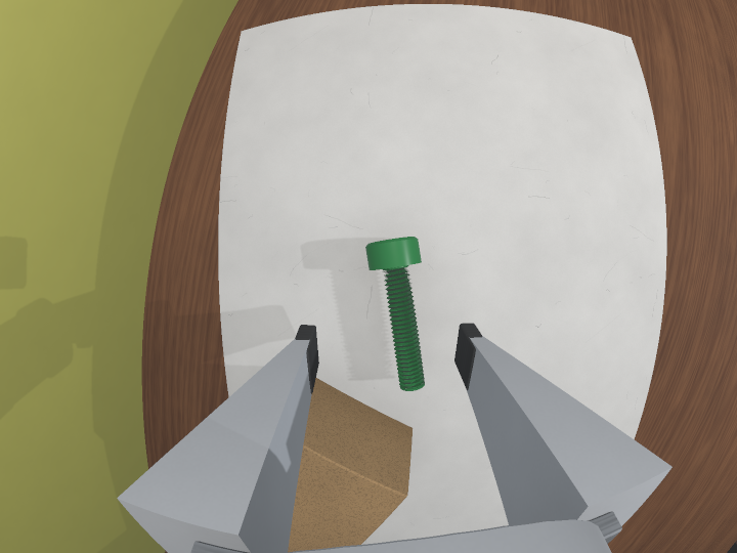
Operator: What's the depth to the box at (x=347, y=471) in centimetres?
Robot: In camera coordinates, the box at (x=347, y=471) has a depth of 13.7 centimetres.
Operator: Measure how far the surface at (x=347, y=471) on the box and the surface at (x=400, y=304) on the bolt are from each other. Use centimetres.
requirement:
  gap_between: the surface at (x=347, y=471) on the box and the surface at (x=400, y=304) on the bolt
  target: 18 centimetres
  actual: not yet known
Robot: As the crow flies, the surface at (x=347, y=471) on the box to the surface at (x=400, y=304) on the bolt is 9.4 centimetres.
